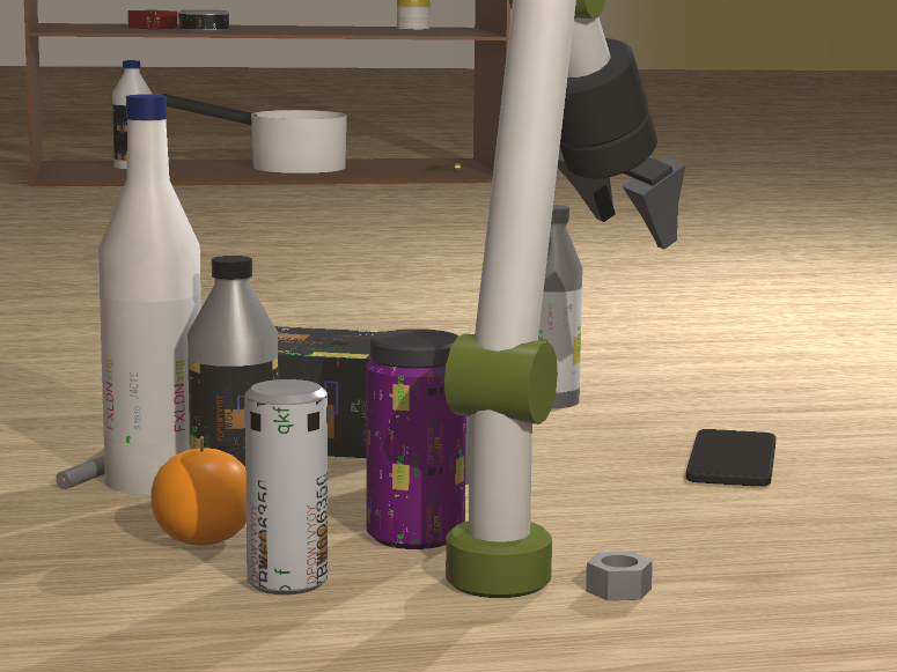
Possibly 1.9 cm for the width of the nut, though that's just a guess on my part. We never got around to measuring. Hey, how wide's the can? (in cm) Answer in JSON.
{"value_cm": 5.2}
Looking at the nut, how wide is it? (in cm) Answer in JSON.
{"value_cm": 4.2}
